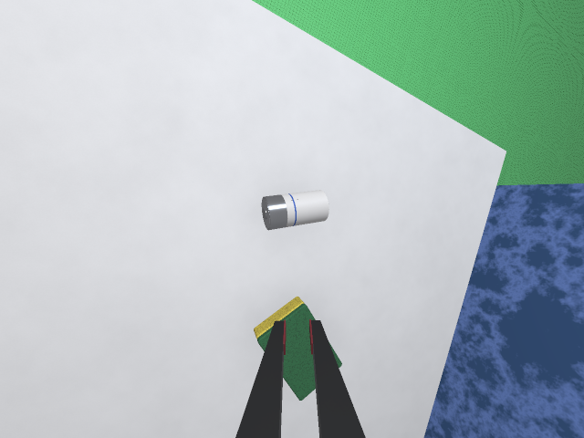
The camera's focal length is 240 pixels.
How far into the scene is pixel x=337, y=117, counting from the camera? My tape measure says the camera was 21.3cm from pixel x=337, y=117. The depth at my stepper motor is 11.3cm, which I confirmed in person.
21.3cm
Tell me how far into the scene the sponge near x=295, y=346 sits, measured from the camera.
around 19.9cm
